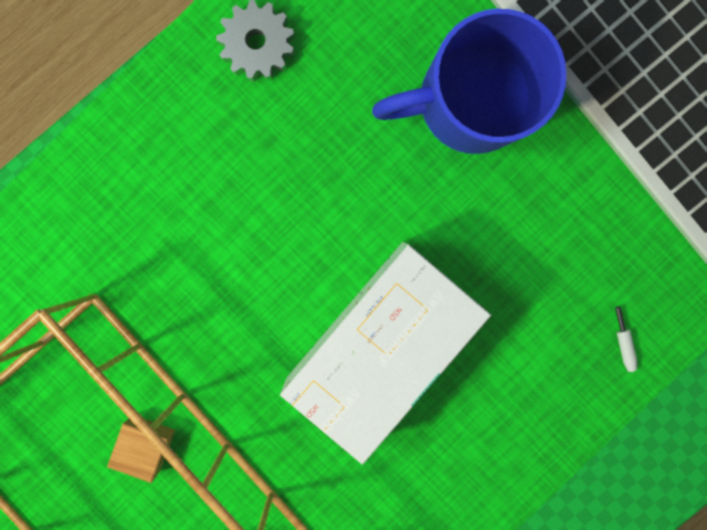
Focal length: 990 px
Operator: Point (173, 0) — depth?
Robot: 141.4 centimeters
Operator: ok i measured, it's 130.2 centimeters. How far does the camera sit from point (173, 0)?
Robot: 130.2 centimeters
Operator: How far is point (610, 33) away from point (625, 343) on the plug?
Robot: 19.8 centimeters
